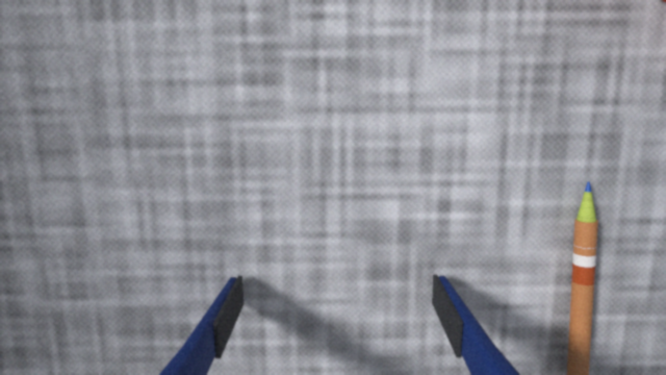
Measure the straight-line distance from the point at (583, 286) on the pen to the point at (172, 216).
About 15.7 cm apart.
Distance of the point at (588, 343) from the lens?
The camera is 16.1 cm from the point at (588, 343).
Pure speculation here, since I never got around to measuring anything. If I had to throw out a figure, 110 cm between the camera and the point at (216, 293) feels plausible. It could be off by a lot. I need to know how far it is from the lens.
About 16.5 cm from the camera.
